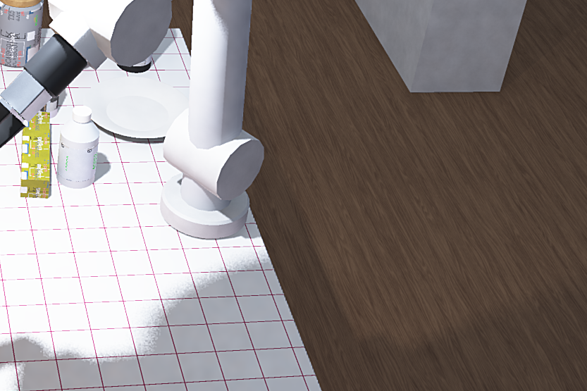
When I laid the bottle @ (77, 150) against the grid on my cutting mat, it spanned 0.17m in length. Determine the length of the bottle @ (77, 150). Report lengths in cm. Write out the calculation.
True size = 17.0 cm (from the question)
No estimate is needed, so the answer is 17.0 cm.
